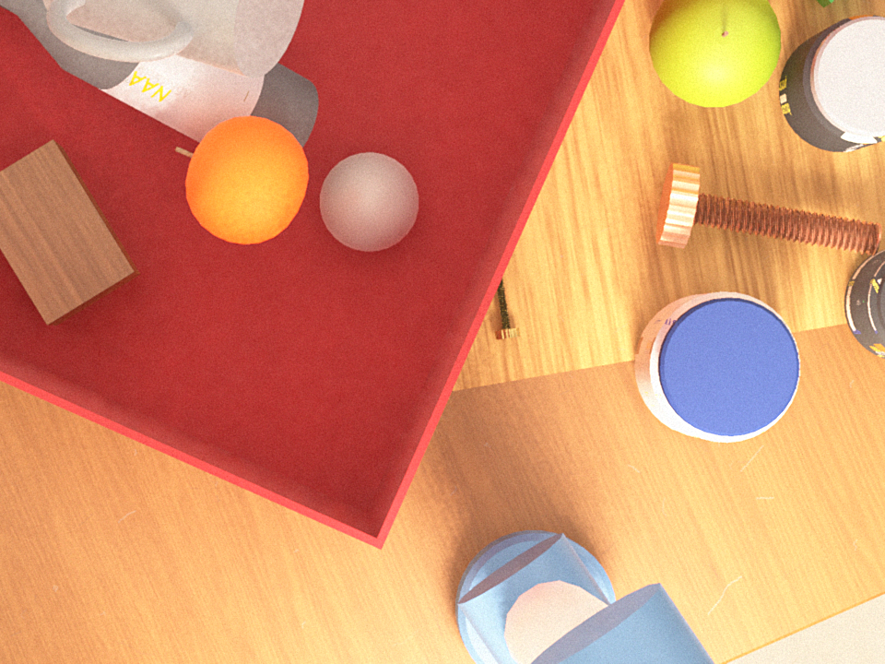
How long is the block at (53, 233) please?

0.09 m

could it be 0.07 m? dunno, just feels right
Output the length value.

0.09 m

